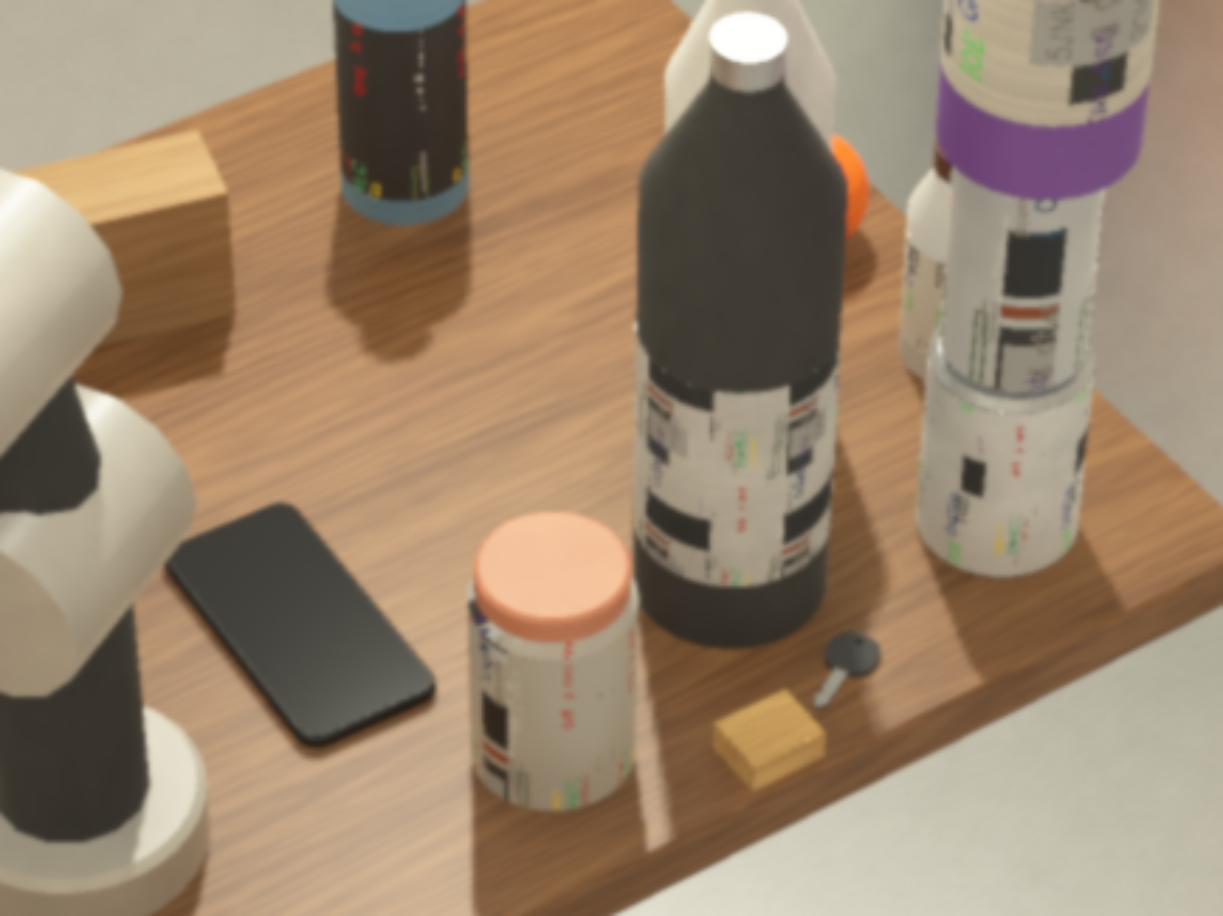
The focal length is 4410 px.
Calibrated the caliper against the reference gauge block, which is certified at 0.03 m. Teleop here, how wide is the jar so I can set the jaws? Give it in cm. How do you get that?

Distance from the camera ≈ 184.1 cm
Opposite edges: (469, 662), (635, 662)
Size in pixels = 635 - 469 = 166 px
Physical size = distance from the camera * size in pixels / focal length = 184.1 * 166 / 4410 = 6.9 cm
